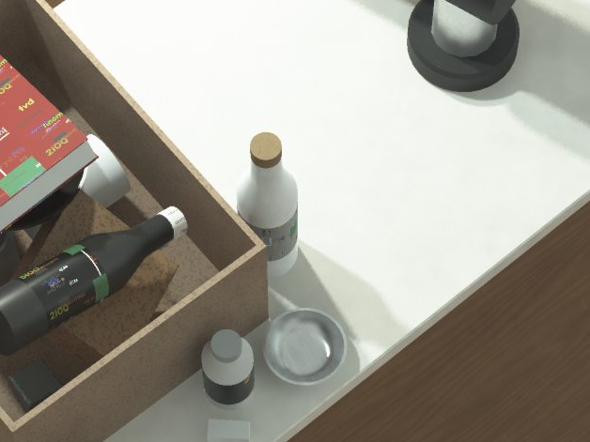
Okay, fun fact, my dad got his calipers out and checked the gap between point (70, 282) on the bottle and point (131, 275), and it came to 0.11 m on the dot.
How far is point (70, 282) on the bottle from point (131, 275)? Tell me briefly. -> 0.11 m
